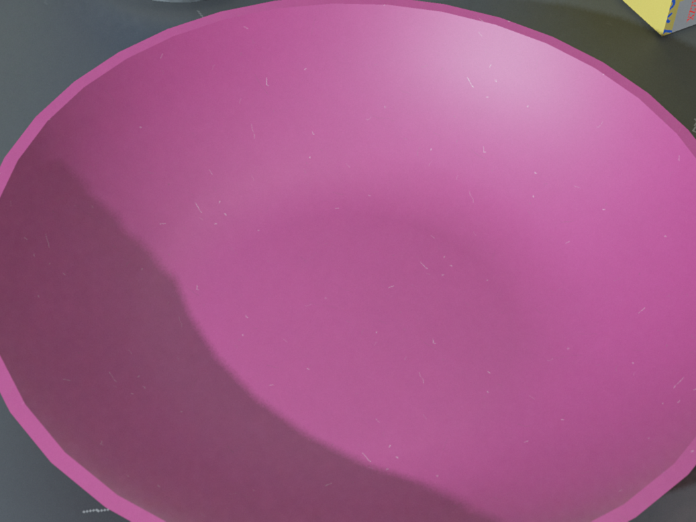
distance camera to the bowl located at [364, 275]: 30 cm.
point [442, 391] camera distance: 28 cm.
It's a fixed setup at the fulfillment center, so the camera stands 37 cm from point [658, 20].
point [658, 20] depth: 37 cm.
